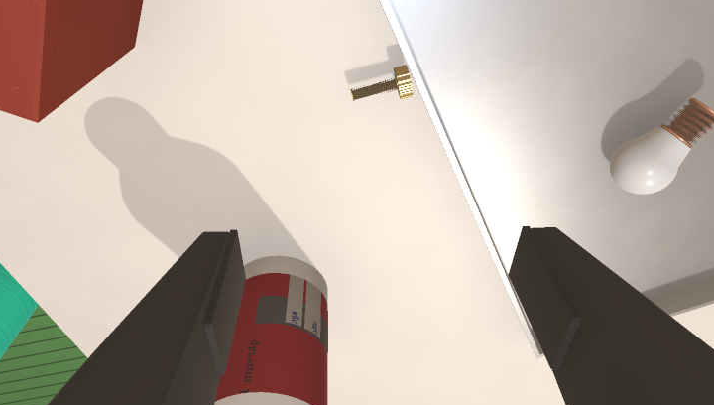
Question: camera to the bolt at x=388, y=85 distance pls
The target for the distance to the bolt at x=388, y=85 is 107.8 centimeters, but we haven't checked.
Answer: Approximately 20.3 centimeters.

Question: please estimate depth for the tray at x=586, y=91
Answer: Approximately 21.7 centimeters.

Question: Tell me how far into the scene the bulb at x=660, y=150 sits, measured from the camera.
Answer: Approximately 21.2 centimeters.

